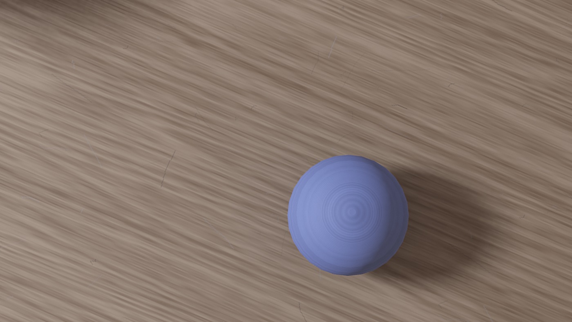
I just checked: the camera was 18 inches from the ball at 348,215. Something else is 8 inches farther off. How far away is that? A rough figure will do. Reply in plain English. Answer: Going by the figure you gave, it's 26 inches.
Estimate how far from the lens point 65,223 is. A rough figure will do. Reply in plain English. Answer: The camera is 20 inches from point 65,223.
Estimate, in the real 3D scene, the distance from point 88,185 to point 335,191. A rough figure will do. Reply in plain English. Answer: I get 4 inches.
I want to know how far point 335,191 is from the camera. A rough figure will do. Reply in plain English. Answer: 18 inches.
